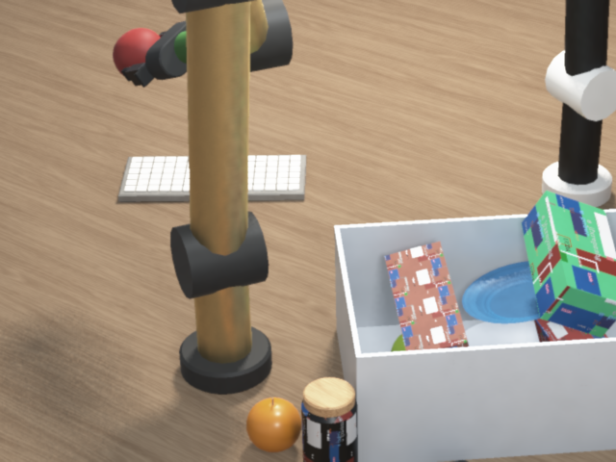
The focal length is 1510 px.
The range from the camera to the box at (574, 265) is 6 feet.
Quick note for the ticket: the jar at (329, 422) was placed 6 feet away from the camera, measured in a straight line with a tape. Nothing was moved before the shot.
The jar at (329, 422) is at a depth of 6 feet.
